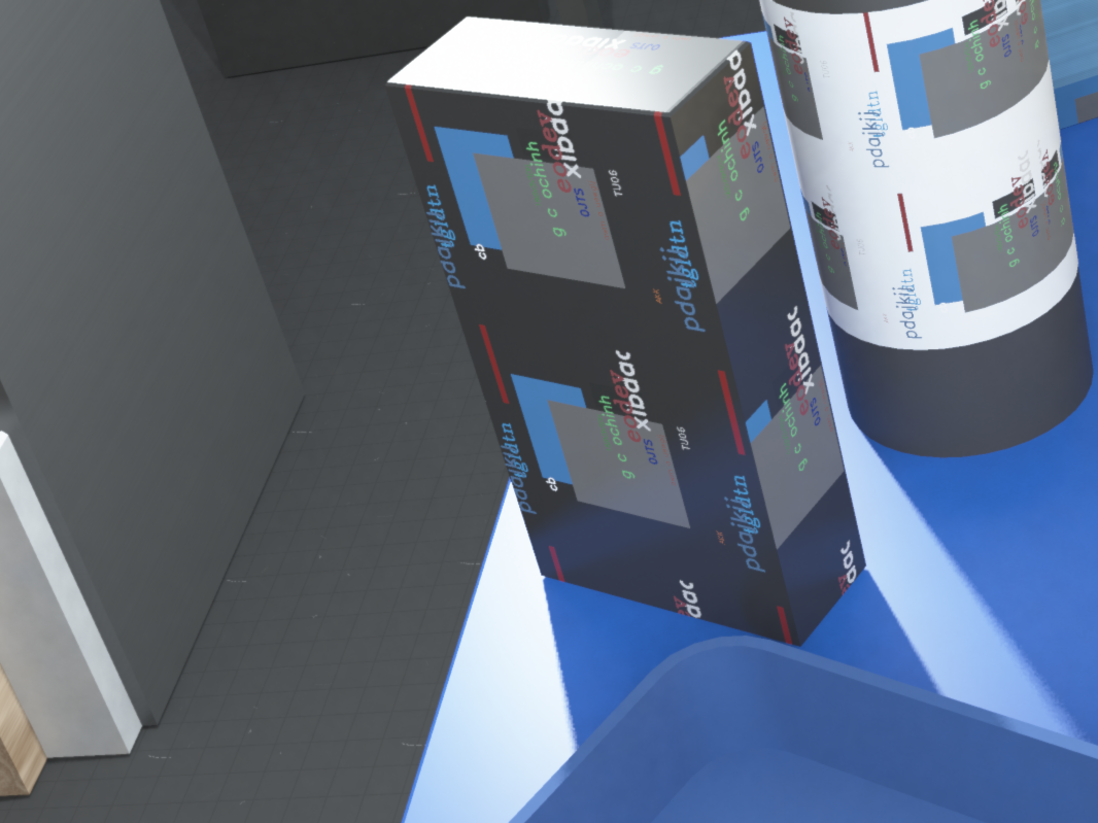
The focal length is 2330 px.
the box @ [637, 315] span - 17.5 cm
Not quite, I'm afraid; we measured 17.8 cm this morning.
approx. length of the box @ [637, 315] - 17.8 cm
